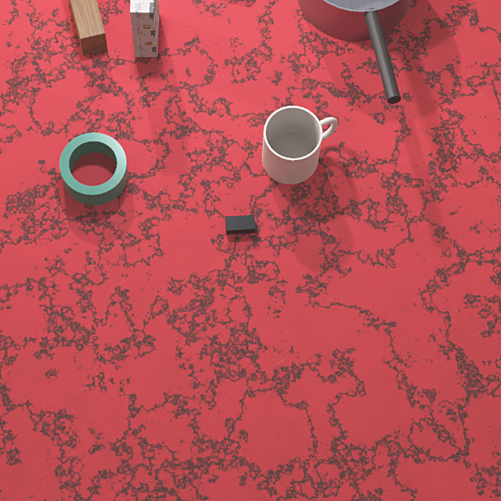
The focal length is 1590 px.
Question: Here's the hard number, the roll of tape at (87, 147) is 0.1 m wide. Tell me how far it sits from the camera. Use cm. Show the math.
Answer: True size = 10.0 cm (as stated)
Edges: (60, 174), (126, 163)
Size in pixels = sqrt((126 - 60)^2 + (174 - 163)^2) = 67 px
Depth = focal length * true size / size in pixels = 1590 * 10.0 / 67 = 237.3 cm
